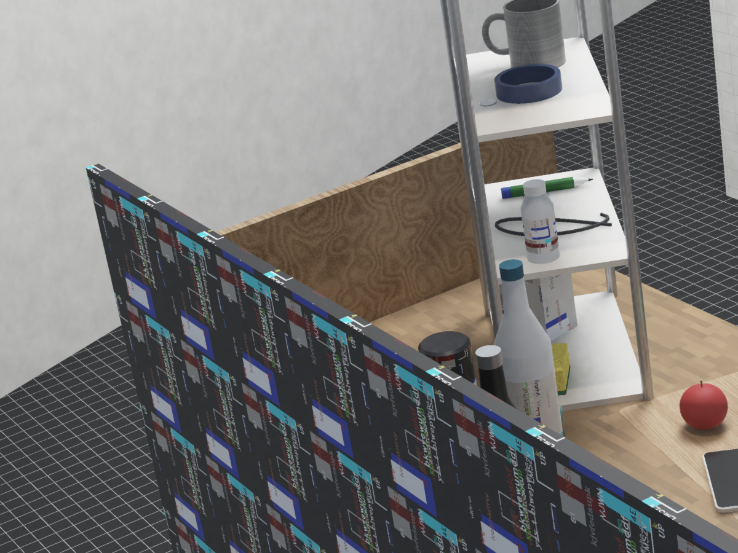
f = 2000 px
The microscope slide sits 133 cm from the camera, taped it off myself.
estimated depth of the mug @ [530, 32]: 280 cm.
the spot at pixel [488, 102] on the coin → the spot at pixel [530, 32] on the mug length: 14 cm.
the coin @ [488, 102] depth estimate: 273 cm.
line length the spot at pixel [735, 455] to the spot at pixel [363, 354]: 63 cm.
